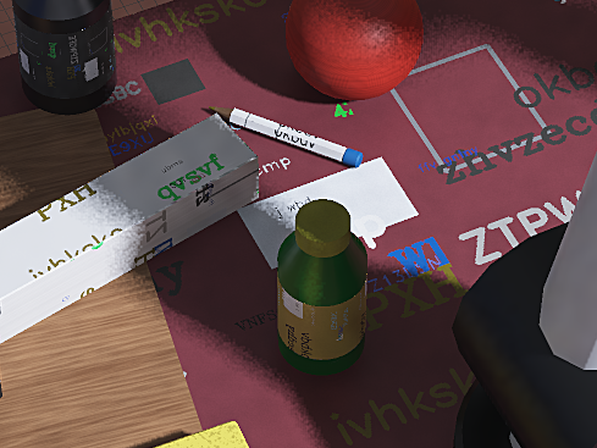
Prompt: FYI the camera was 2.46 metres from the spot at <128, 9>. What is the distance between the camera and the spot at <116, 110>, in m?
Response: 1.57 metres.

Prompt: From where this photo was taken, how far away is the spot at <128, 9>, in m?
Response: 2.46 metres.

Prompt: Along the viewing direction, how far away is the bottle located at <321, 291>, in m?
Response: 1.39 metres.

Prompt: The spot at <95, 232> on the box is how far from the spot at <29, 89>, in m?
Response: 0.14 metres.

